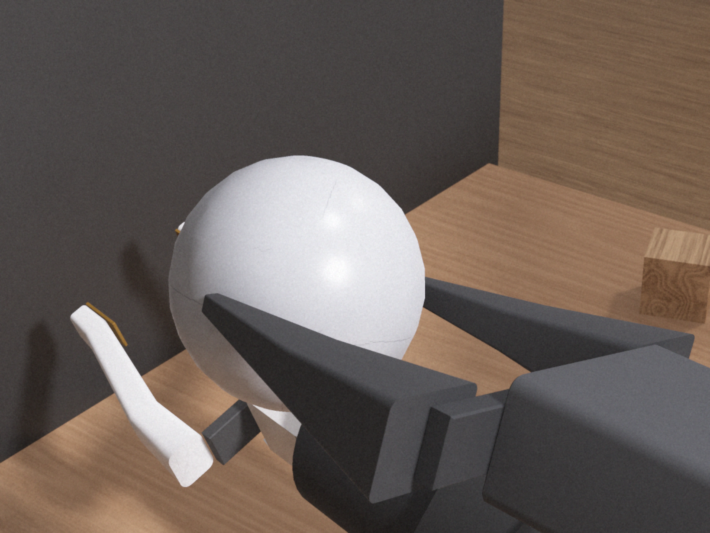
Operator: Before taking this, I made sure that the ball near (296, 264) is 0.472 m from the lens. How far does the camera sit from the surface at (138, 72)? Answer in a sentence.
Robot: The surface at (138, 72) is at a depth of 0.983 m.
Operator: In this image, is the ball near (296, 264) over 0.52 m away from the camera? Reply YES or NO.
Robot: NO
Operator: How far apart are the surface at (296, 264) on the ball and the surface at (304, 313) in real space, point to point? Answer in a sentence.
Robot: From the surface at (296, 264) on the ball to the surface at (304, 313) it is 0.015 m.
